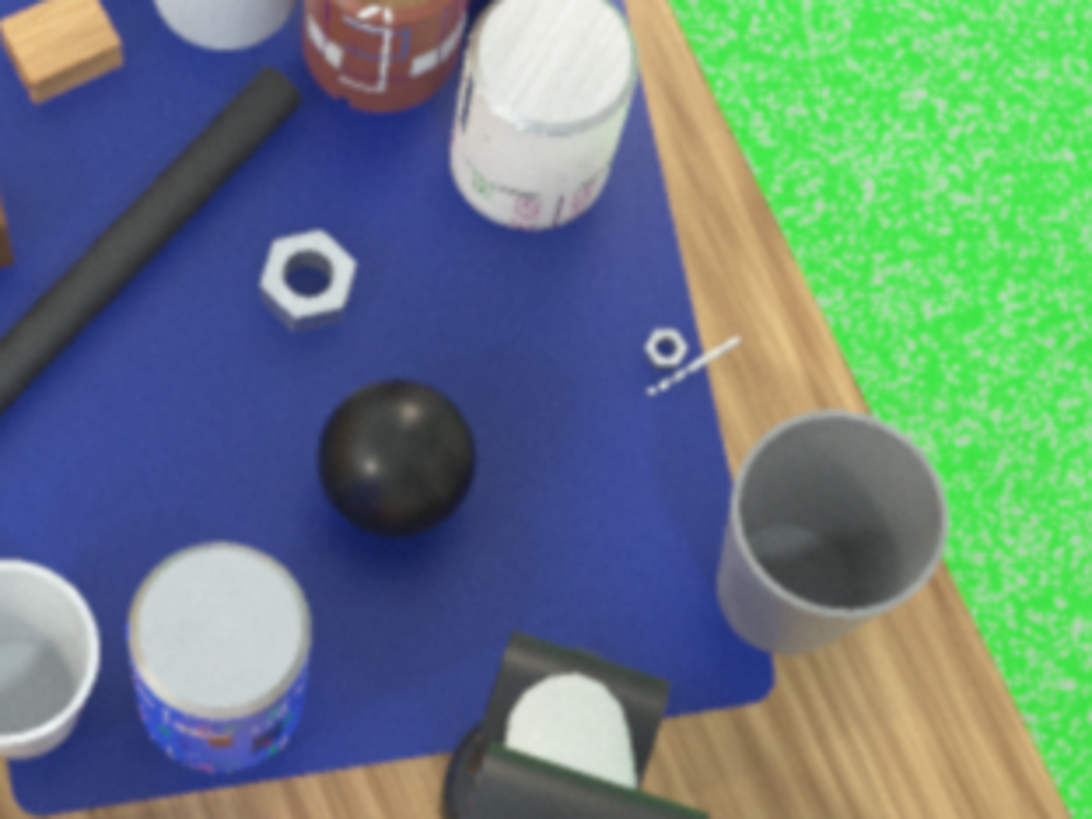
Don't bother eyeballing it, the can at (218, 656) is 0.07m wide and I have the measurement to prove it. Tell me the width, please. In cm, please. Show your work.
Actual size ~ 7.0 cm (as stated)
Answer: 7.0 cm
